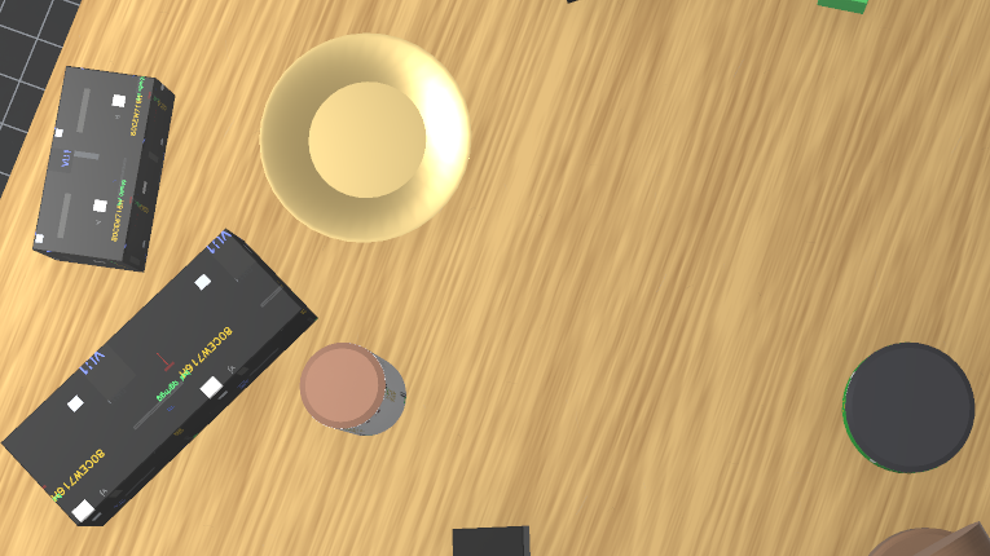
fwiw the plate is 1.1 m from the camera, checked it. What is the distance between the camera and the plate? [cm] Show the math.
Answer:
Distance from the camera ≈ 110.0 cm (from the question)
No estimate is needed, so the answer is 110.0 cm.
